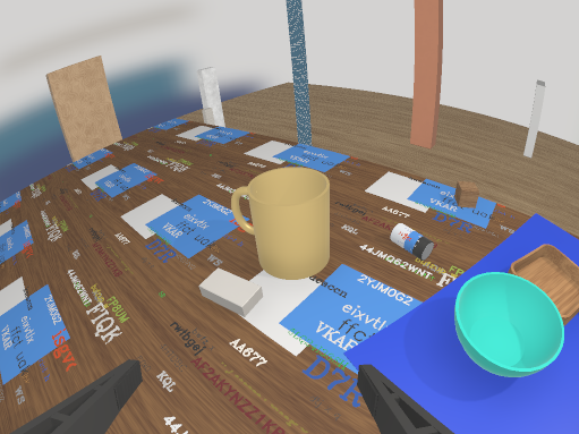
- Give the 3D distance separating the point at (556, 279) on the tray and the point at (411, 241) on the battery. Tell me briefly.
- Roughly 0.205 m in a straight line.
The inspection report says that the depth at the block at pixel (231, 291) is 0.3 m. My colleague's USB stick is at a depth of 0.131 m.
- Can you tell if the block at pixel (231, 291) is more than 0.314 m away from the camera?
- No.
